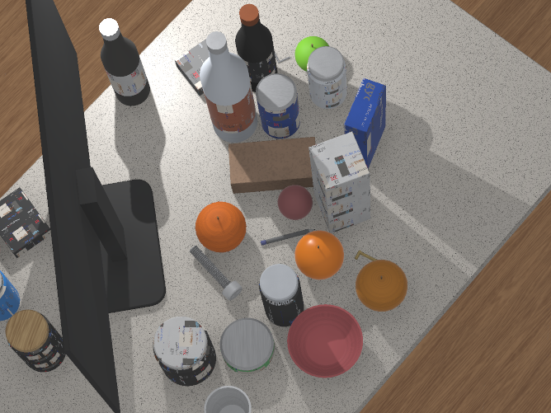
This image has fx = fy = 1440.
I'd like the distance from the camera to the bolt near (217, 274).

About 2.3 meters

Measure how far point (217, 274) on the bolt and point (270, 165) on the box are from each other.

About 0.2 meters

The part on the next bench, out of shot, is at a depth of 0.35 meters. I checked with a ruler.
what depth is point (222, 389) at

About 2.18 meters

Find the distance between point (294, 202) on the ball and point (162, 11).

About 1.14 meters

